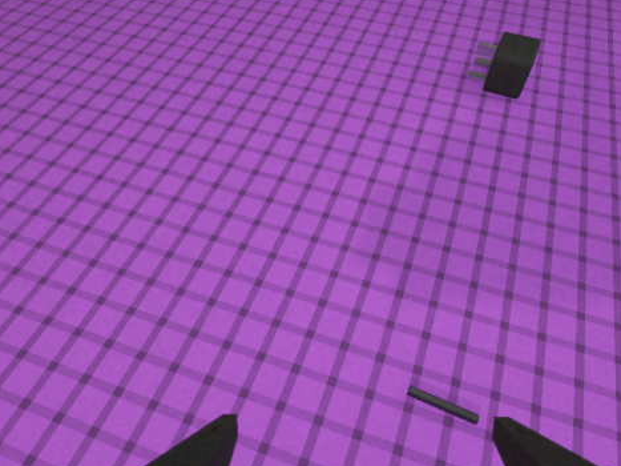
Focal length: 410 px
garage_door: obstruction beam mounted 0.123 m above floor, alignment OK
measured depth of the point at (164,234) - 0.267 m
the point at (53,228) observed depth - 0.275 m
